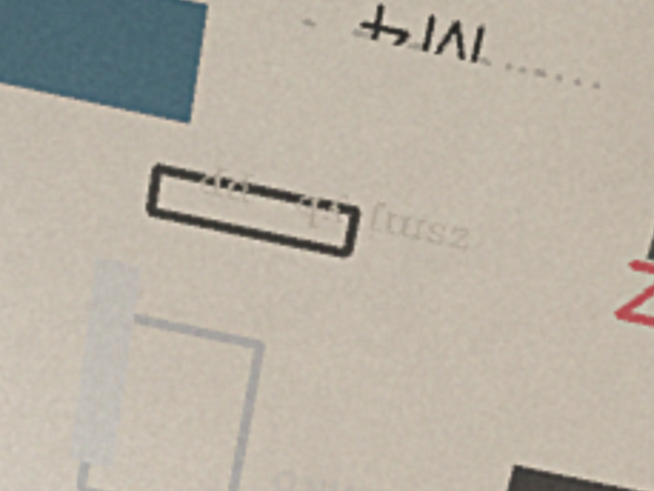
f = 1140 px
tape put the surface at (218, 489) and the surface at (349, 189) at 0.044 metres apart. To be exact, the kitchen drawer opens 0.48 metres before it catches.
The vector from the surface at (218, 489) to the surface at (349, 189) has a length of 0.044 metres.
